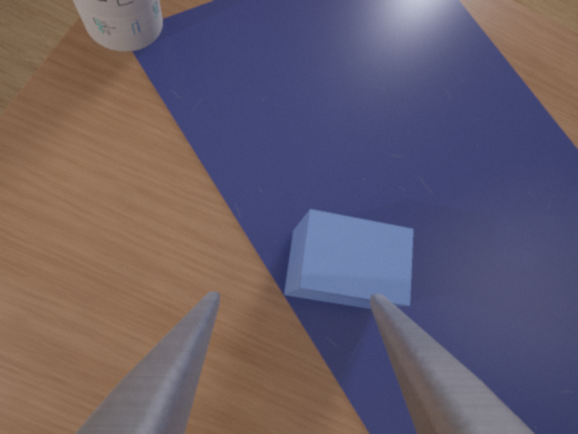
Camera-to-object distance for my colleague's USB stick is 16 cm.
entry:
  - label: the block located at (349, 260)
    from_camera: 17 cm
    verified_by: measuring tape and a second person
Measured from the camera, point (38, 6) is 107.6 cm away.
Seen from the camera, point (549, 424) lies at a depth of 20.9 cm.
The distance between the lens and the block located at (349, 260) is 17 cm.
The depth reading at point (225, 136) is 22.1 cm.
